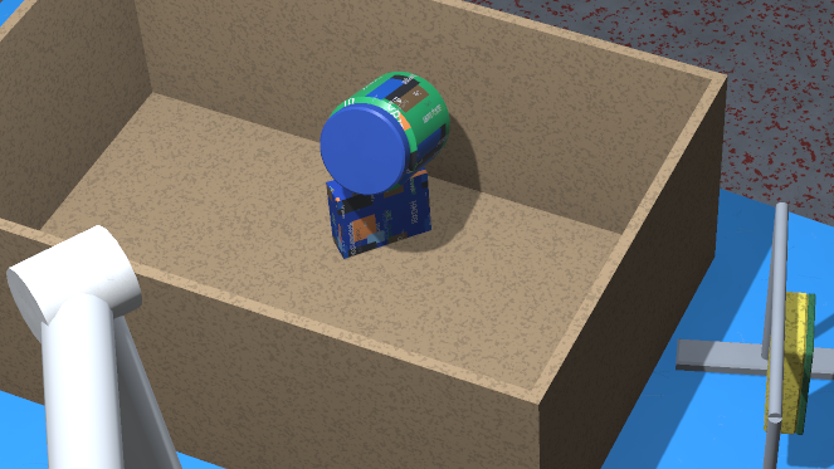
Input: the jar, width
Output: about 8 cm
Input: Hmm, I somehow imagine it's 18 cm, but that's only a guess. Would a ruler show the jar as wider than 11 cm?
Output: no
